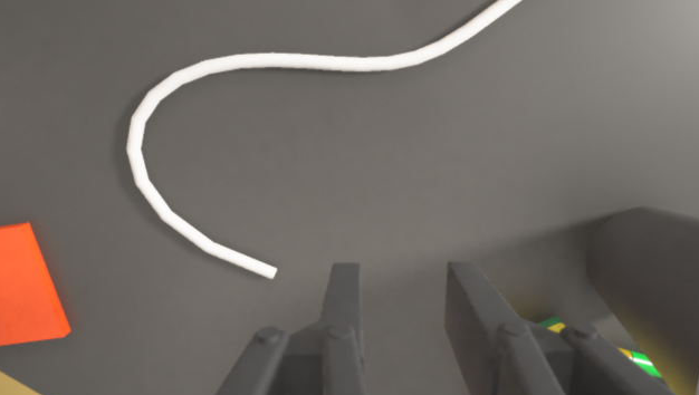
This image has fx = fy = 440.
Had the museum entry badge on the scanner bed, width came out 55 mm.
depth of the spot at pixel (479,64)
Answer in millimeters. 220 mm
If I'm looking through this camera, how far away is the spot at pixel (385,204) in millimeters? 241 mm
